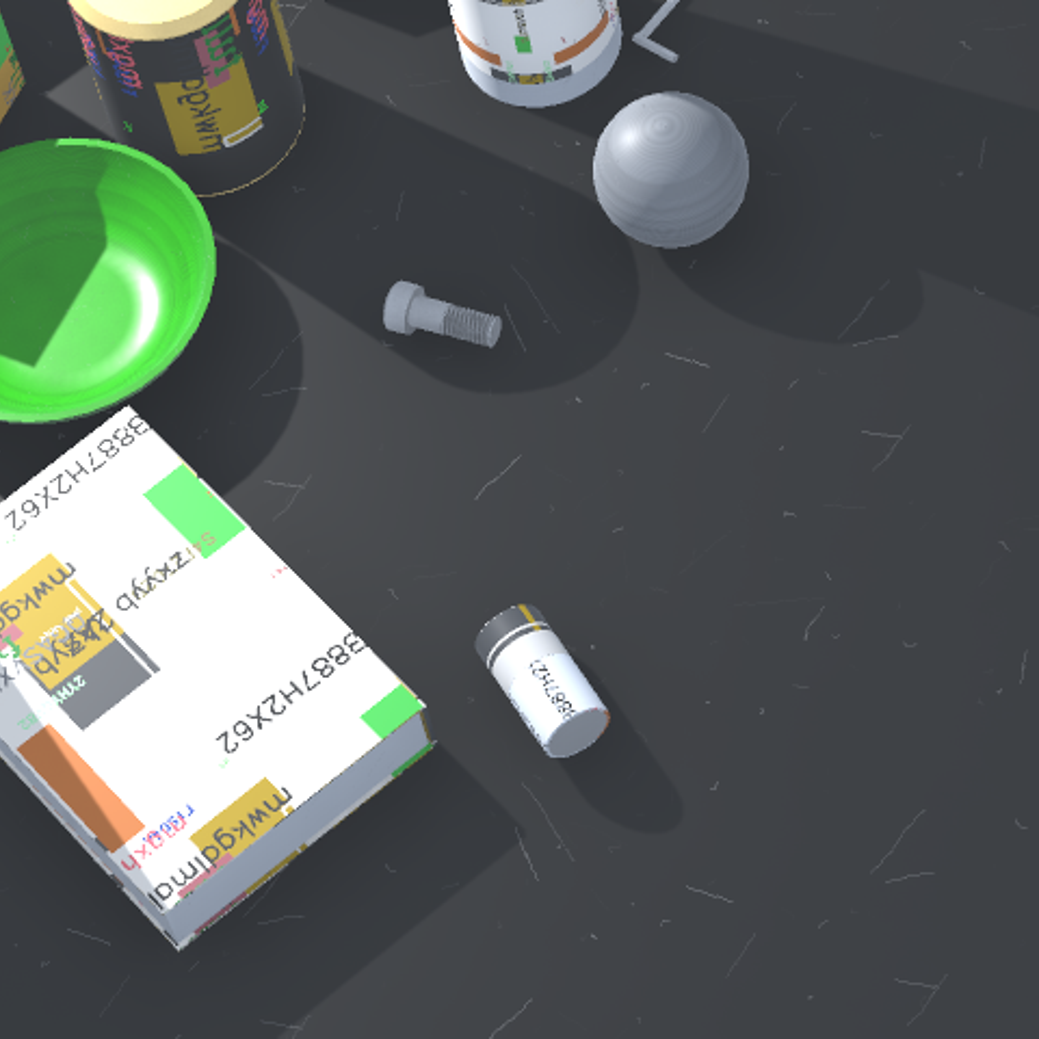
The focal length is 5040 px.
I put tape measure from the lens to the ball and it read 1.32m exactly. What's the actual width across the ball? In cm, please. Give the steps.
Distance from the camera = 132.0 cm (from the question)
Edges: (601, 135), (739, 204)
Size in pixels = √((739 - 601)² + (204 - 135)²) = 154 px
Physical size = distance from the camera · size in pixels / focal length = 132.0 · 154 / 5040 = 4.0 cm
